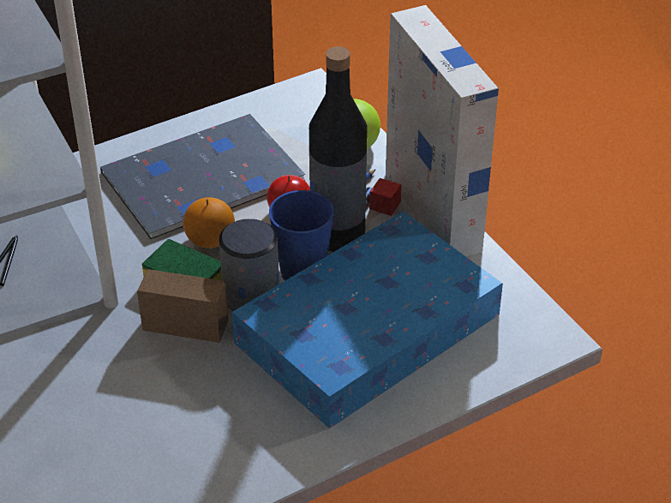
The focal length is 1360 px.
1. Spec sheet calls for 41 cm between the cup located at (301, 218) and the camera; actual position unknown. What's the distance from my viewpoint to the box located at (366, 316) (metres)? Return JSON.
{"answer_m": 1.69}
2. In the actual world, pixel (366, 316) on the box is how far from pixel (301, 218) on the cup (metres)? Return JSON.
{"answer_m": 0.19}
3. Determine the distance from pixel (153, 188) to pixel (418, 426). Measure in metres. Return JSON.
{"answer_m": 0.56}
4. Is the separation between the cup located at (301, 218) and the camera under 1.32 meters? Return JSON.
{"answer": false}
